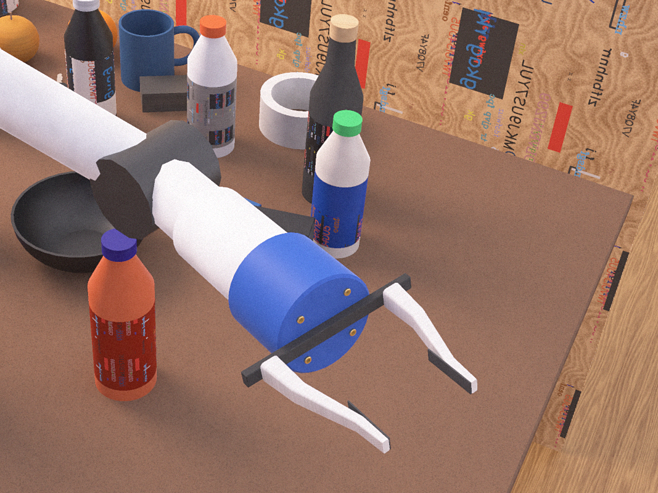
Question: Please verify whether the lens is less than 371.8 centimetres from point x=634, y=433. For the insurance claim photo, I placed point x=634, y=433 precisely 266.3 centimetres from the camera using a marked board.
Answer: yes

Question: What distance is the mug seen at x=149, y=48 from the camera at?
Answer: 177.3 centimetres

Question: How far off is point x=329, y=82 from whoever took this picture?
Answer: 151.5 centimetres

